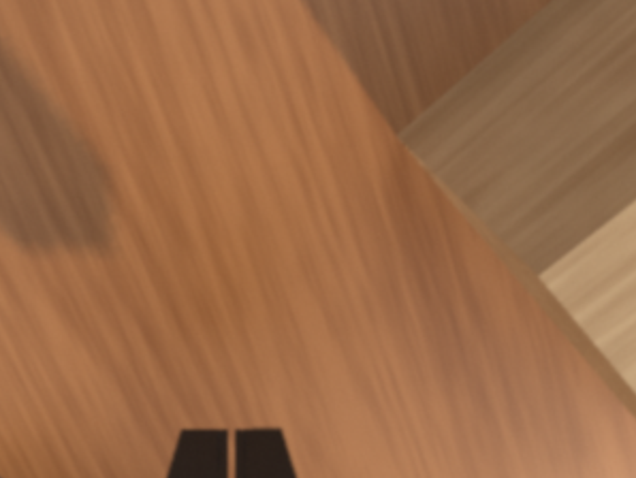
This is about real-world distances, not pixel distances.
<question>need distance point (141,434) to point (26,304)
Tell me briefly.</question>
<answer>My estimate is 3 cm.</answer>
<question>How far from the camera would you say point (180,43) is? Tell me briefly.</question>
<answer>That's 12.2 cm.</answer>
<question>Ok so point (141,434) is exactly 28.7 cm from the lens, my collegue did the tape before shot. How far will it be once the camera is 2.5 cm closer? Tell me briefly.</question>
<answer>It works out to 26.2 cm.</answer>
